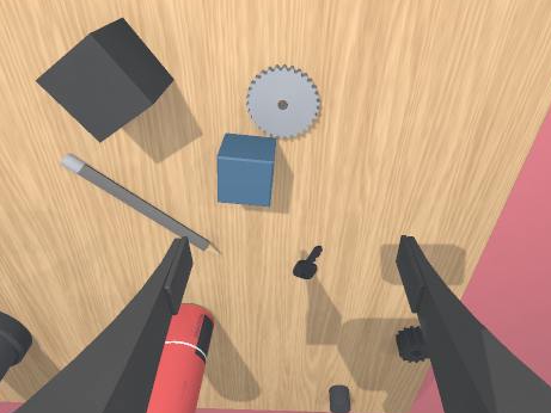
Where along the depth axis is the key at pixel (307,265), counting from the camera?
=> approx. 13.9 in
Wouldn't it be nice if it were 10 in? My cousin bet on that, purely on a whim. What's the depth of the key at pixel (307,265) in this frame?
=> approx. 13.9 in
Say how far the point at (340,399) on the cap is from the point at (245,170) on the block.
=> approx. 13.8 in
